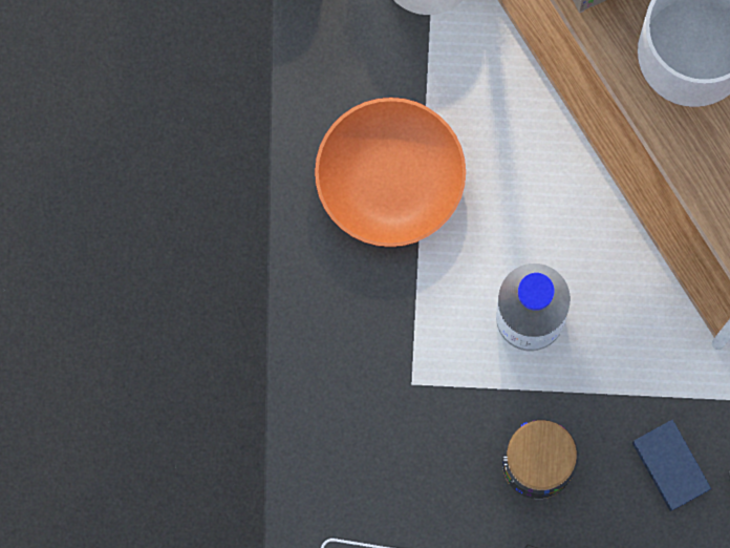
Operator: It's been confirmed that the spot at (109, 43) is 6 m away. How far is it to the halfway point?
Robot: 3 m
